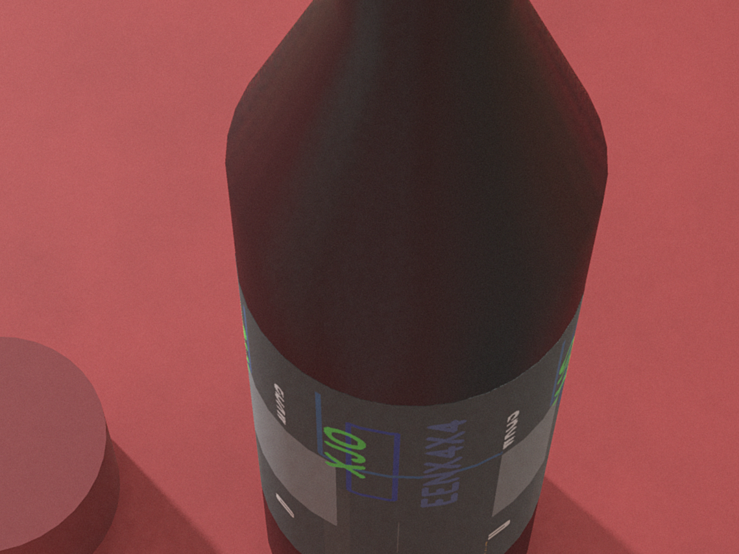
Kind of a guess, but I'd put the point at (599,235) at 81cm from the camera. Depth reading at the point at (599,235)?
about 57.6cm
